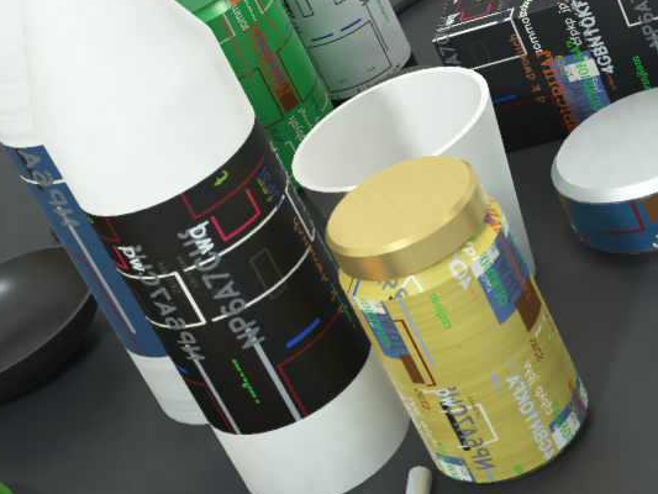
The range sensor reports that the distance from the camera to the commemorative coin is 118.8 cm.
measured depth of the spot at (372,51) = 98.3 cm
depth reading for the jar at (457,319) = 64.7 cm
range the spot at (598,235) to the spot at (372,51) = 24.5 cm
